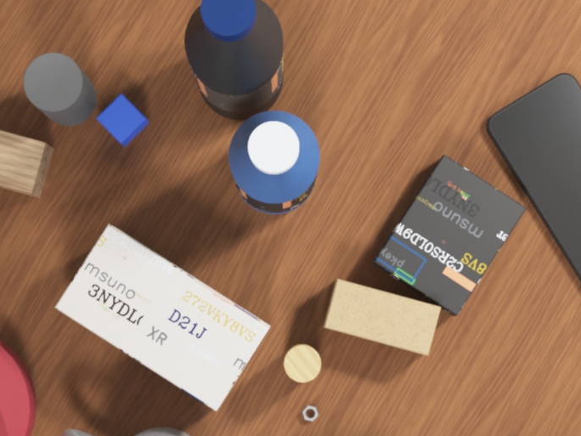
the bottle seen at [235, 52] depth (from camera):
85.2 centimeters
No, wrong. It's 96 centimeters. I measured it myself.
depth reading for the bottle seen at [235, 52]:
96 centimeters
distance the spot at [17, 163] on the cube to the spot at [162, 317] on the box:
17 centimeters
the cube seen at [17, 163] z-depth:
112.2 centimeters
